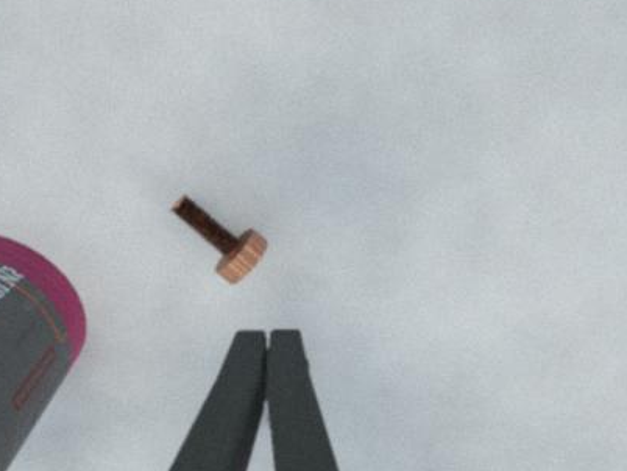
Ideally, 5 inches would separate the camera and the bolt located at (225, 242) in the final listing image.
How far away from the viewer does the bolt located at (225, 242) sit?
about 6 inches
